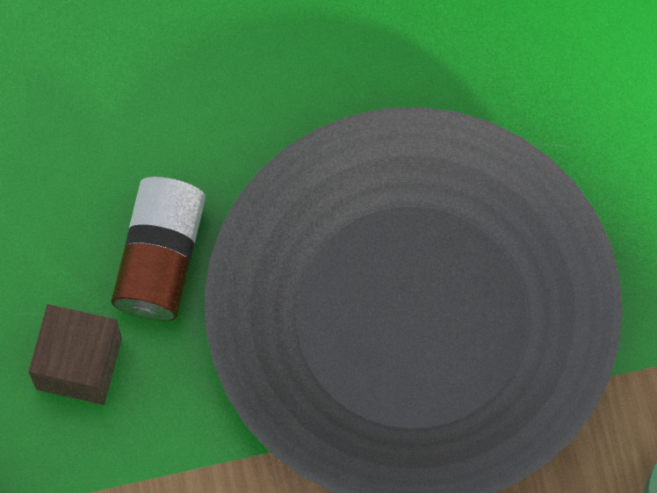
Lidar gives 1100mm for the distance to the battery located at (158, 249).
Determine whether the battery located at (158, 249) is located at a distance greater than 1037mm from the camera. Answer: yes
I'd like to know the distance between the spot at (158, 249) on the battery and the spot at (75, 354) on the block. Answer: 60mm
